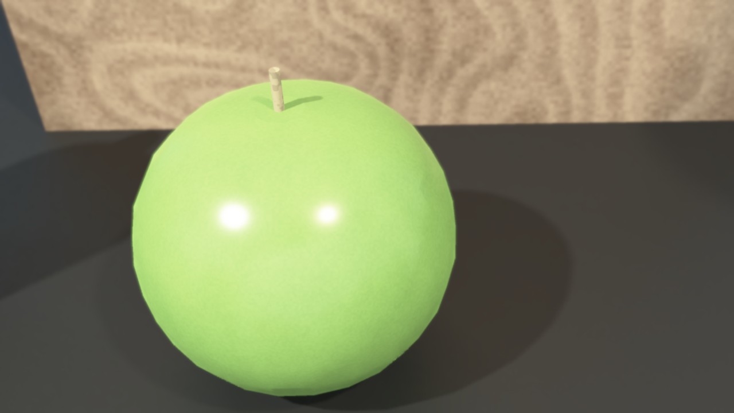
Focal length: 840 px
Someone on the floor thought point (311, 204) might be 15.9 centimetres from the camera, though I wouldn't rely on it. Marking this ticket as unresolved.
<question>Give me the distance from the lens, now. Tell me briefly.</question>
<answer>Approximately 17.8 centimetres.</answer>
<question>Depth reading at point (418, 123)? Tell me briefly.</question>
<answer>About 32.4 centimetres.</answer>
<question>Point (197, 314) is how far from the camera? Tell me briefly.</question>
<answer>Somewhere near 18.5 centimetres.</answer>
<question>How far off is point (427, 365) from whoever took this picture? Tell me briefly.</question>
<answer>Estimated at 22.9 centimetres.</answer>
